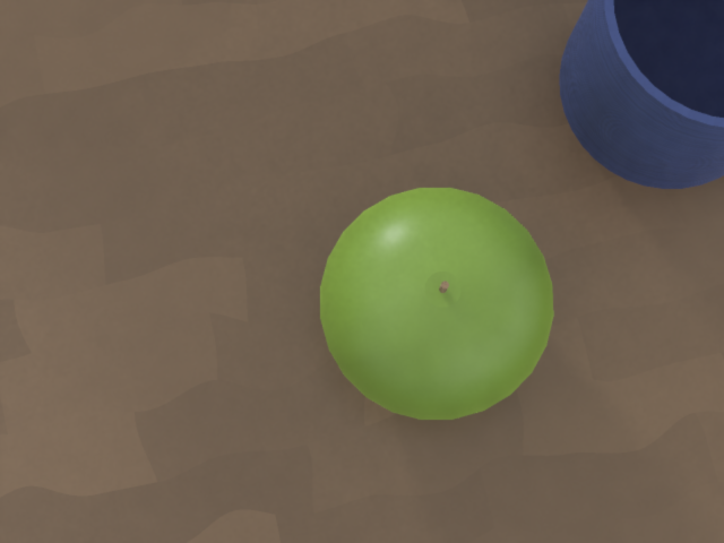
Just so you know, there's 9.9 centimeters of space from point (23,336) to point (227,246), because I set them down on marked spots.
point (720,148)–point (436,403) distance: 15 centimeters
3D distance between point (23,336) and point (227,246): 9.9 centimeters
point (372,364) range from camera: 47 centimeters
